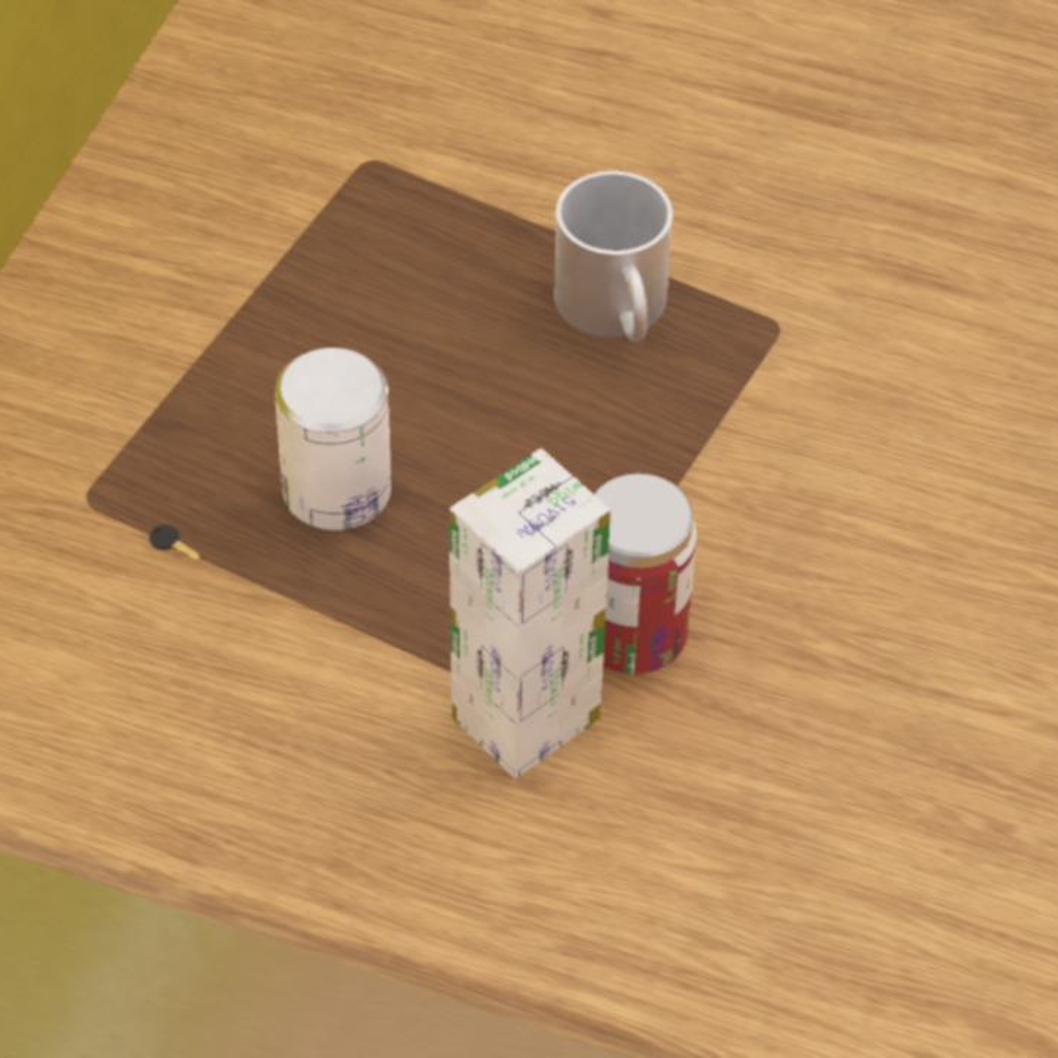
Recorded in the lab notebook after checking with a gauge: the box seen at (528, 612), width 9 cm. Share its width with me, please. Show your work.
Actual size ~ 9.0 cm (given)
So the width is 9.0 cm.
